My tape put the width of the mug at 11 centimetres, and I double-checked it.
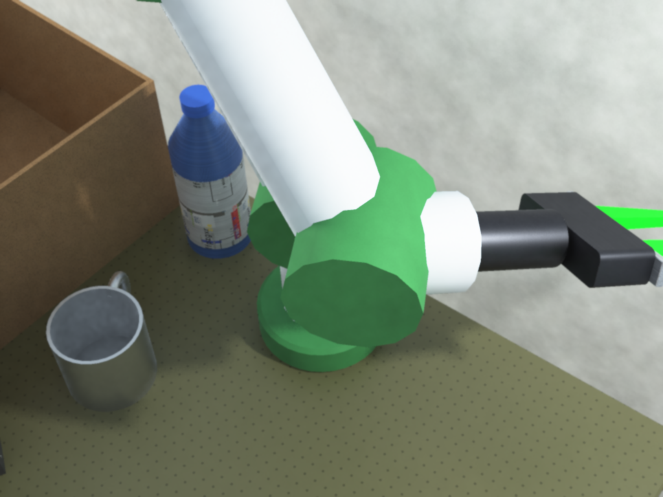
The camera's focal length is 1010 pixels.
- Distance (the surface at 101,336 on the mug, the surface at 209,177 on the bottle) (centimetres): 25
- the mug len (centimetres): 16
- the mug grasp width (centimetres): 11
